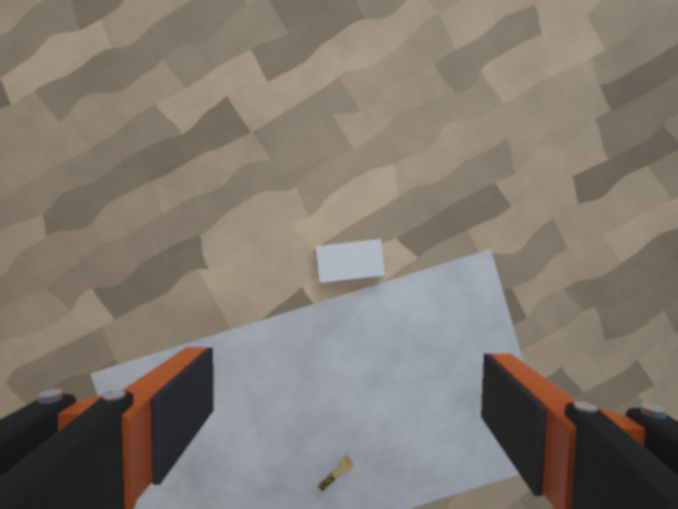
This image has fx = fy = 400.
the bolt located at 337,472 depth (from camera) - 38.8 cm.
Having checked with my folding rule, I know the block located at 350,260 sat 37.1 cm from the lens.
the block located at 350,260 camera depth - 37.1 cm.
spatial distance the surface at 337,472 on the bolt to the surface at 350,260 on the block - 20.6 cm.
